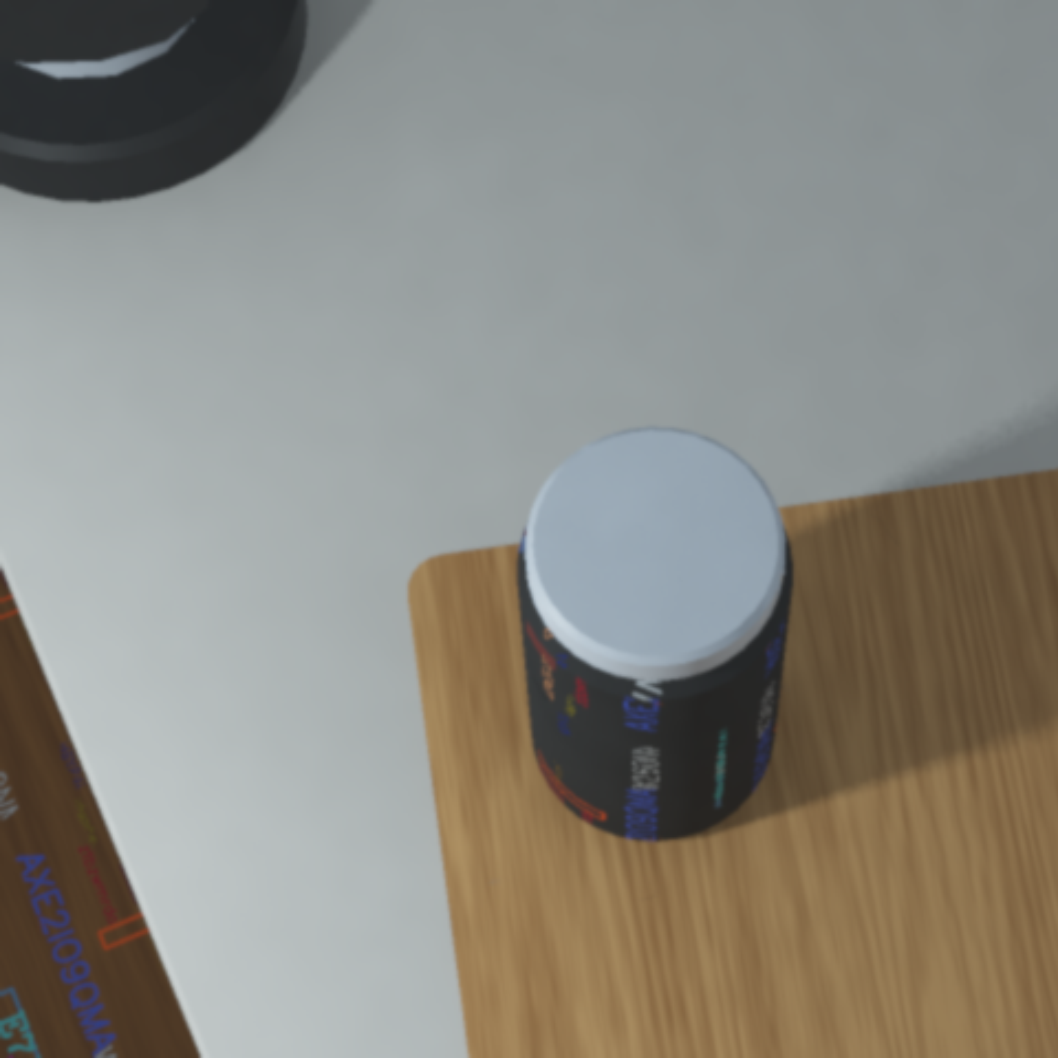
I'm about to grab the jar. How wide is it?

7.2 centimetres

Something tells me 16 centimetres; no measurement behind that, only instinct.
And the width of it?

7.2 centimetres

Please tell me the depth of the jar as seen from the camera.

84.7 centimetres

